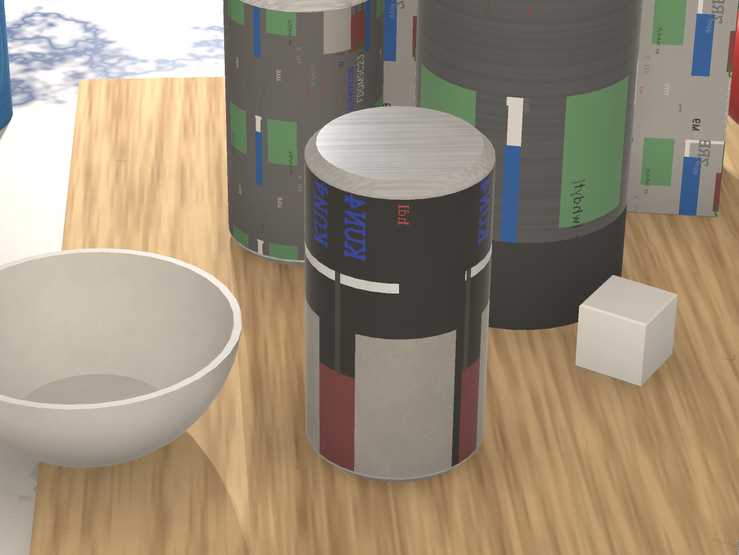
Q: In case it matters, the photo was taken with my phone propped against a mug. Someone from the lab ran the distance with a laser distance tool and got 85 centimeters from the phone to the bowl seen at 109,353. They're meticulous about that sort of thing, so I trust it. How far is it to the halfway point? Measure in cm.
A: 42.5 centimeters.
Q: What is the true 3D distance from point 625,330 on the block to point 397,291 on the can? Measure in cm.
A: 12.9 centimeters.
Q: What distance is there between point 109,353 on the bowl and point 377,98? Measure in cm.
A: 15.9 centimeters.
